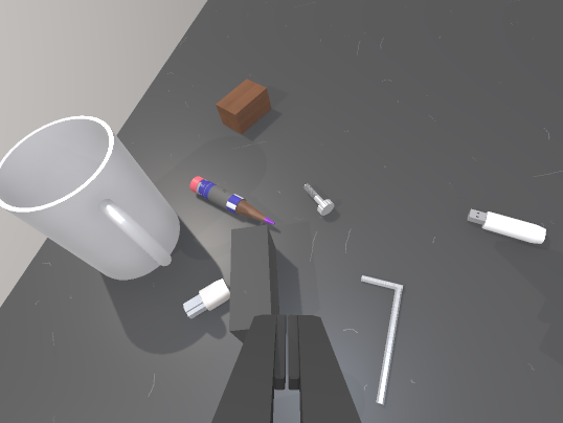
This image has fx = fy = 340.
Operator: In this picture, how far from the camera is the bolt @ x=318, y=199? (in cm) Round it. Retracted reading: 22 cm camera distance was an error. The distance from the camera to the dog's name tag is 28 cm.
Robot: That's 30 cm.
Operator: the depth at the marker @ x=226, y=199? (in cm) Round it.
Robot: Roughly 31 cm.
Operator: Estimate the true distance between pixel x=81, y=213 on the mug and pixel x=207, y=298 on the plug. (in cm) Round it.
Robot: roughly 11 cm
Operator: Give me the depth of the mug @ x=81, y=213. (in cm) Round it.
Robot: Roughly 22 cm from the viewpoint.
